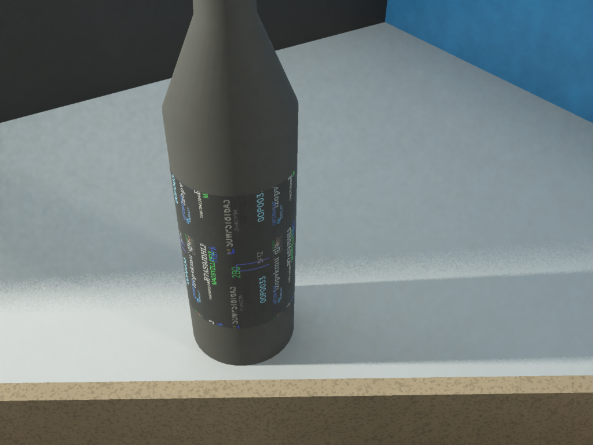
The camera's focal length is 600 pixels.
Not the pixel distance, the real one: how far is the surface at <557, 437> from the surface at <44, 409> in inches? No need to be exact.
7 inches
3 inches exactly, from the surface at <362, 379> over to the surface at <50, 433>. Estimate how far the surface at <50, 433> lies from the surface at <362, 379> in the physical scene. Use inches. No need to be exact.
3 inches
